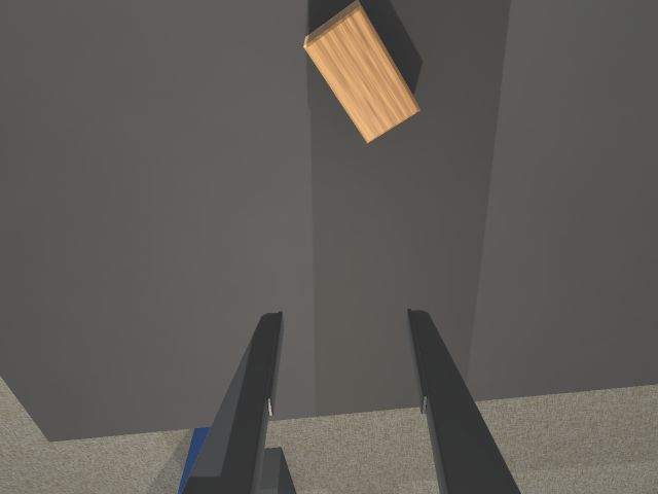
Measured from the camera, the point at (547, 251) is 37 centimeters away.
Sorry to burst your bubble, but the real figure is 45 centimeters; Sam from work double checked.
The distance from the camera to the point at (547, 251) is 45 centimeters.
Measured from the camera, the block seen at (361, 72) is 32.9 centimeters away.
